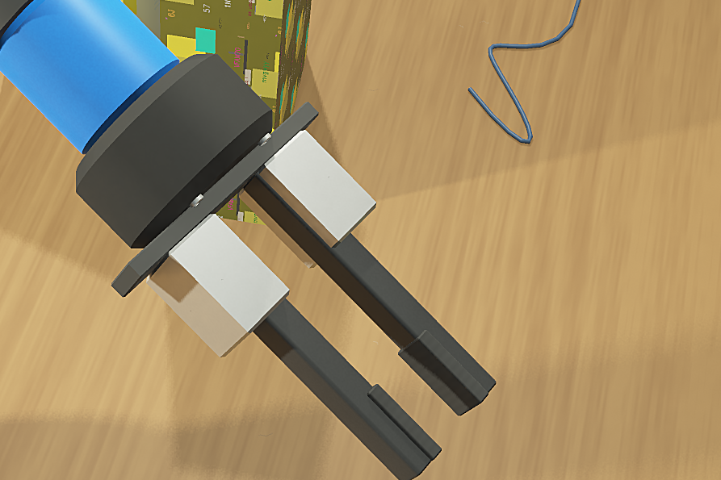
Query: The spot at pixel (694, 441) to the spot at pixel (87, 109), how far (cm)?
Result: It's about 51.3 cm.
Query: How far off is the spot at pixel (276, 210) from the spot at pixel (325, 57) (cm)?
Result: ~56.3 cm
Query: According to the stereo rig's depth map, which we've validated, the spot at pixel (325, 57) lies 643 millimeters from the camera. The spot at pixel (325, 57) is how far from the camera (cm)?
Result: The camera is 64.3 cm from the spot at pixel (325, 57).
